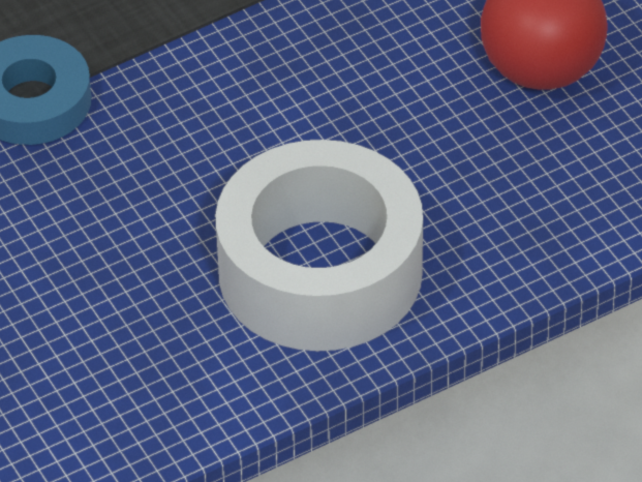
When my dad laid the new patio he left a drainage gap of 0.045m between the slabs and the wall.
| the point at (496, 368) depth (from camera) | 2.9m |
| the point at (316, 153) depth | 2m |
